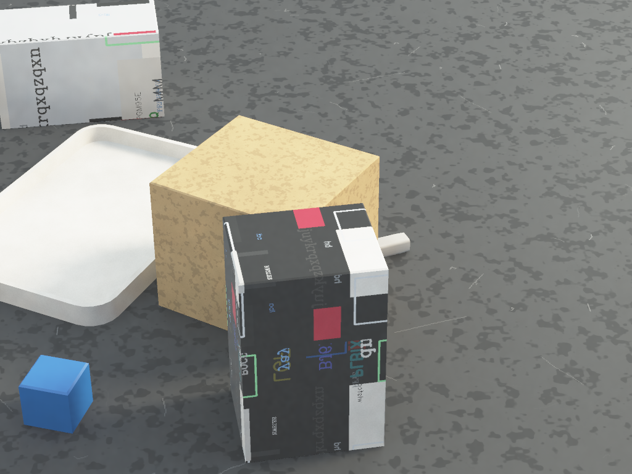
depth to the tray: 1016 mm
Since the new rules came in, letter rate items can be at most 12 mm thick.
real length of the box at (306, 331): 135 mm
